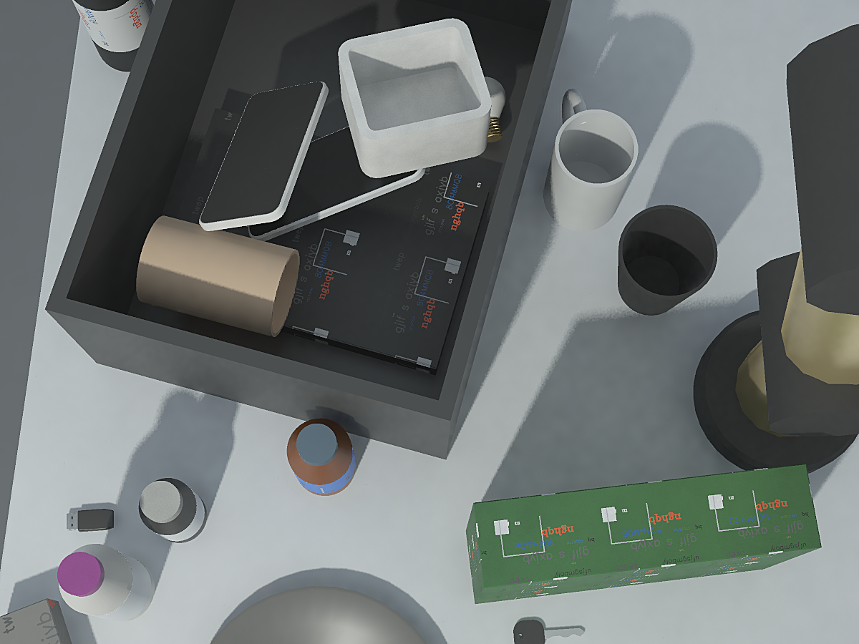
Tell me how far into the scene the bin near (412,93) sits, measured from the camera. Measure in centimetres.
Approximately 114.2 cm
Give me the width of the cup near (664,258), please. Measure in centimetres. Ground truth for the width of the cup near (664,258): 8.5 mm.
It looks closer to 8.5 cm, so I'd double-check that 8.5 mm.
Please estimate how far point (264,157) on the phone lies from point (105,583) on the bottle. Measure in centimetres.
Approximately 34.3 cm
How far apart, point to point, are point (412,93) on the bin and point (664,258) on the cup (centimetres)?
Approximately 25.6 cm
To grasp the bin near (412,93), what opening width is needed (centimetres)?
Approximately 10.8 cm
